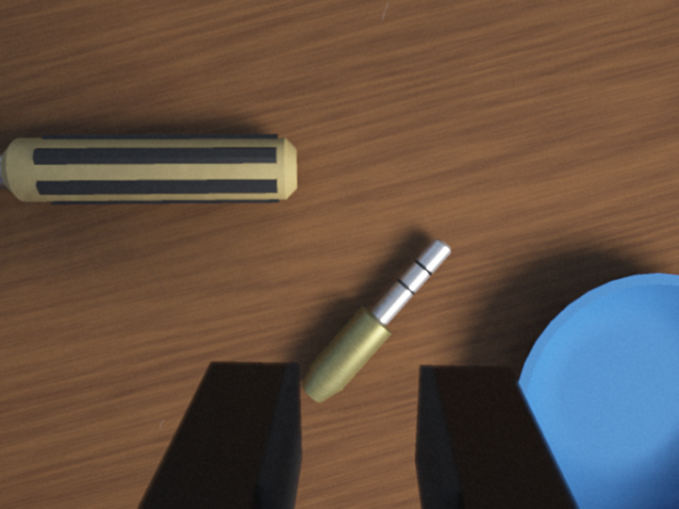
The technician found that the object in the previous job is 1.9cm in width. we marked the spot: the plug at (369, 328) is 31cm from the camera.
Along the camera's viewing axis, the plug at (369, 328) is 31cm out.
